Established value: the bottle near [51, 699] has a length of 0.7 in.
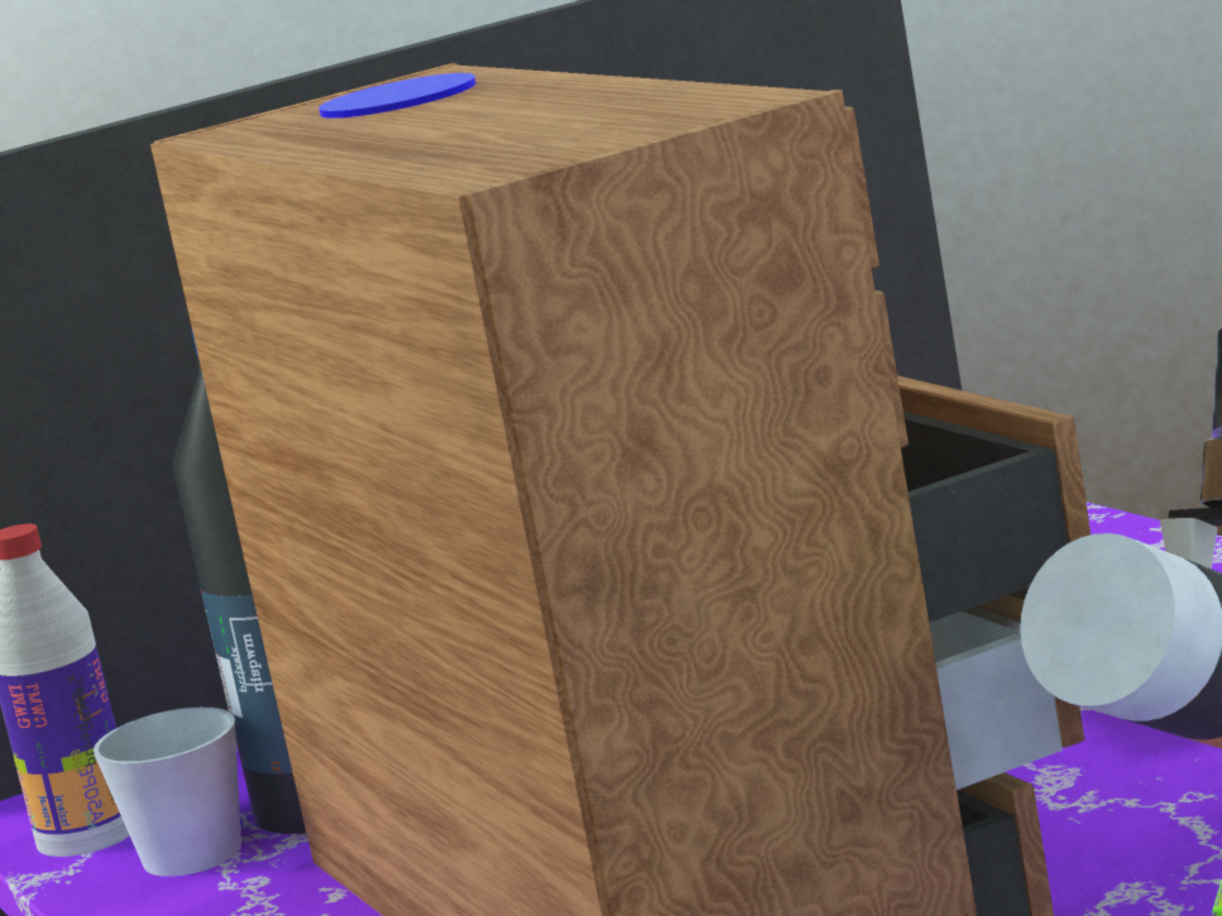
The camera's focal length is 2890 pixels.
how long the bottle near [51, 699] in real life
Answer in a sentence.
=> About 0.7 feet, going by the photo. Is 0.7 in a typo?
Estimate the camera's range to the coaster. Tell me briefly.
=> Close to 5.1 feet.
